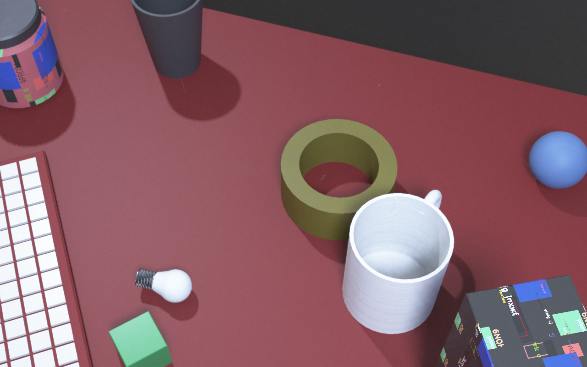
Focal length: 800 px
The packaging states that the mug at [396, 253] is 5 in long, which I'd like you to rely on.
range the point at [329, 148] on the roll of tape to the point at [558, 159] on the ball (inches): 8.7
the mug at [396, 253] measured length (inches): 5
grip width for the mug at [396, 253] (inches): 3.2
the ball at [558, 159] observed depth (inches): 29.9
